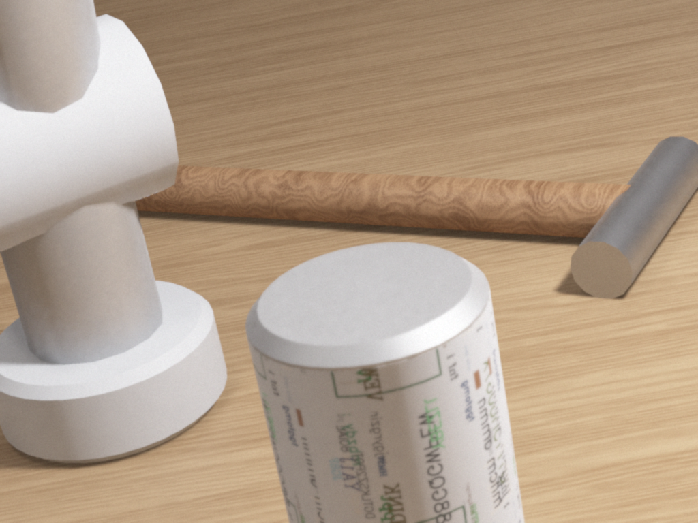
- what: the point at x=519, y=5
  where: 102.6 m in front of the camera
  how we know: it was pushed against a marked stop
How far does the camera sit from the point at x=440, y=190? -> 71.2 cm
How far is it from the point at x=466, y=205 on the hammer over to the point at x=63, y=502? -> 23.8 cm
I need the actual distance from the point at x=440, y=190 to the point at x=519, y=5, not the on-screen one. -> 35 cm
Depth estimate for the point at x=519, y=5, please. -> That 102.6 m doesn't fit this picture. I'd estimate 102.6 cm.
